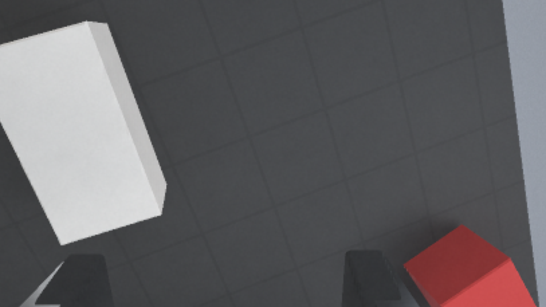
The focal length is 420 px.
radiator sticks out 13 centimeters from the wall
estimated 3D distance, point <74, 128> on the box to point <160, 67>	4.6 centimeters.
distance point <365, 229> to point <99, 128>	13 centimeters.
